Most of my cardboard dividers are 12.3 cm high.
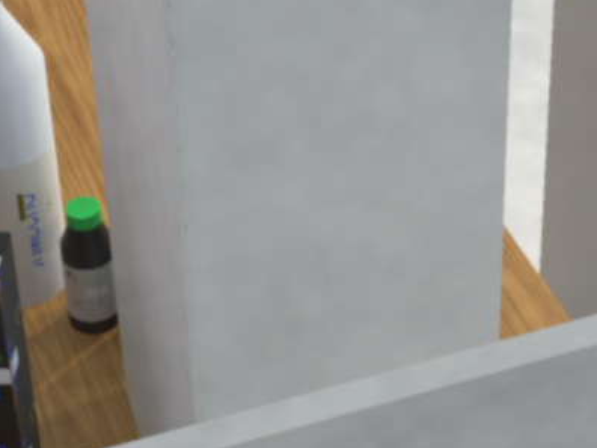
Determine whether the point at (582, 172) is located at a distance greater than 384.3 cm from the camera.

No

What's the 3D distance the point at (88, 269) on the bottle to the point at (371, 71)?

Around 64.1 cm

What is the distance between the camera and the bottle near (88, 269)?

Around 191.8 cm

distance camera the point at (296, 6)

Around 128.8 cm

